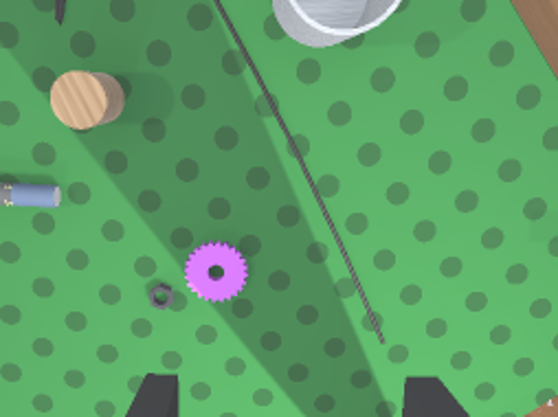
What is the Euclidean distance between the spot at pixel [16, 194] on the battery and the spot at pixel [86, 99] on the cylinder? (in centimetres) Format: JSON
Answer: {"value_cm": 11.1}
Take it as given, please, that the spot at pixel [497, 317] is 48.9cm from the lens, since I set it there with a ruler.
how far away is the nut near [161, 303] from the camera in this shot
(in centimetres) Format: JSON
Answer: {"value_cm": 45.8}
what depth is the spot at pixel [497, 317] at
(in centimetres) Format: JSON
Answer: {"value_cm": 48.9}
